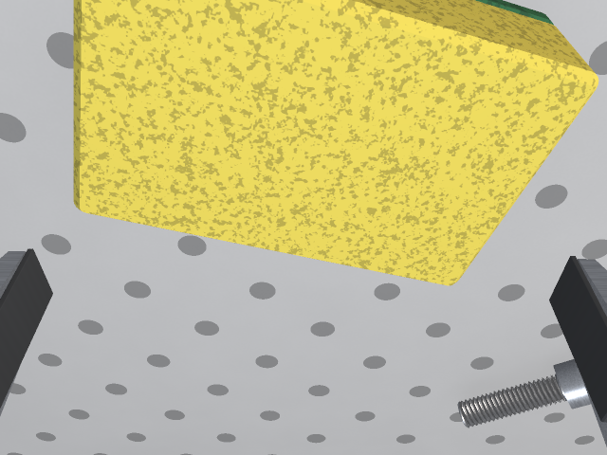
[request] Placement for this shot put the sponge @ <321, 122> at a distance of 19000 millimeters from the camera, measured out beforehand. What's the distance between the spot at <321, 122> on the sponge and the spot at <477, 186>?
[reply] Around 40 millimeters, point to point.
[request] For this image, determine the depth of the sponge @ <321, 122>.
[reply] About 114 millimeters, going by the photo. Is 19000 millimeters a typo?
